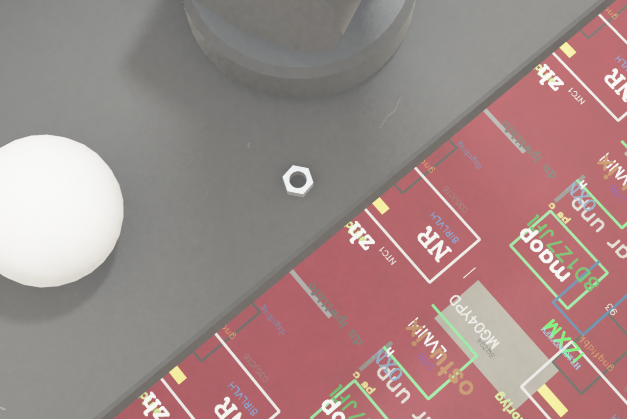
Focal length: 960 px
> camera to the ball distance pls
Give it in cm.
39.1
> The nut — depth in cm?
45.5
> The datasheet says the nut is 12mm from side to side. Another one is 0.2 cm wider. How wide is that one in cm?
1.4
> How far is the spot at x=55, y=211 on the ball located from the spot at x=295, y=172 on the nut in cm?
10.9
